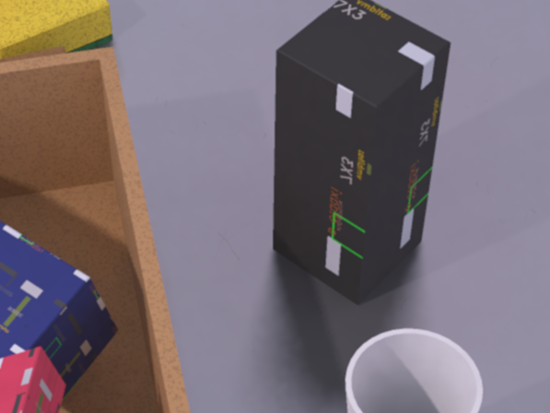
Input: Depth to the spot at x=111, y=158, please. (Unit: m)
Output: 0.912 metres
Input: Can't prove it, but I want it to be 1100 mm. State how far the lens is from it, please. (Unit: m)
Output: 0.912 metres
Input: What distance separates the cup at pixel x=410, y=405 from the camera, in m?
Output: 0.767 metres
